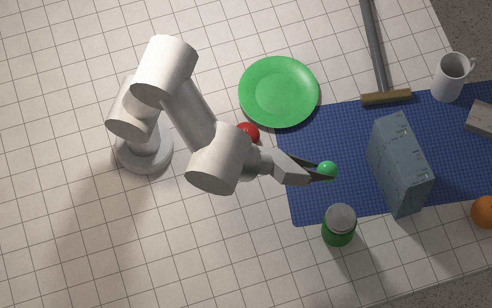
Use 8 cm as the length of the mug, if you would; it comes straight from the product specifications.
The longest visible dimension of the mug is 8 cm.
